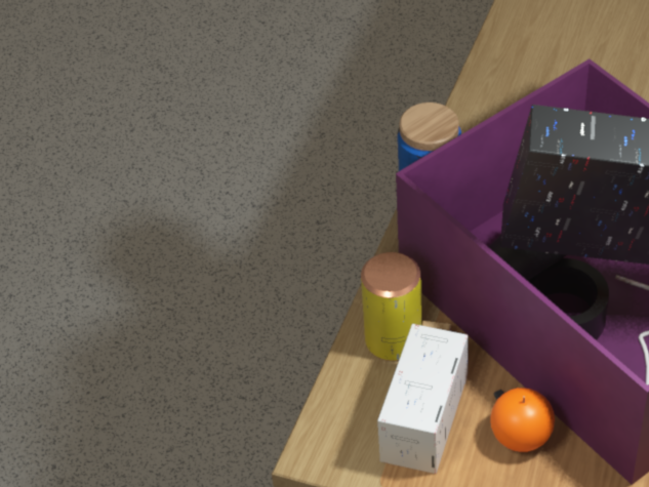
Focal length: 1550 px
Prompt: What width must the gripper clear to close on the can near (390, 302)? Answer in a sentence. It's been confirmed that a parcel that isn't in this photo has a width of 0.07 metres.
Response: The span of the can near (390, 302) from edge to edge is 0.06 metres.

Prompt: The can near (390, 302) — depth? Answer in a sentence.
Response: The distance from the camera to the can near (390, 302) is 1.7 metres.

